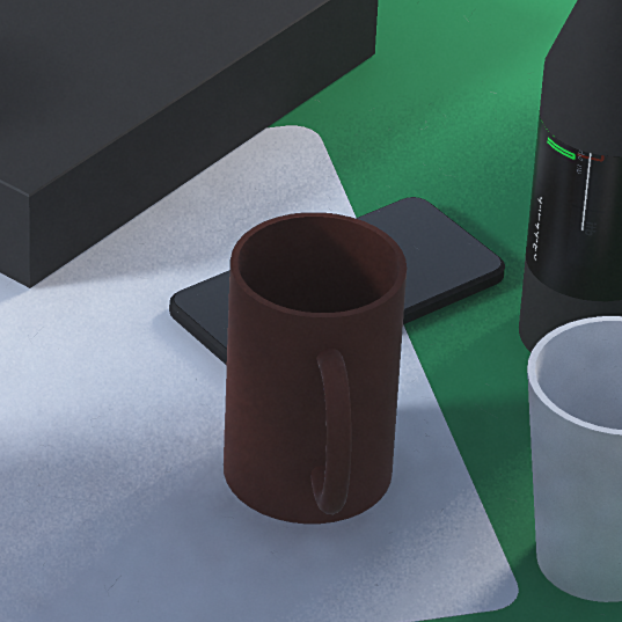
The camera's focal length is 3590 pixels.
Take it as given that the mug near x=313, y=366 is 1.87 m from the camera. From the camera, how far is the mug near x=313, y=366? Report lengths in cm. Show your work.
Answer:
Depth: about 187.0 cm (given)
There's nothing to calculate: the depth is 187.0 cm.
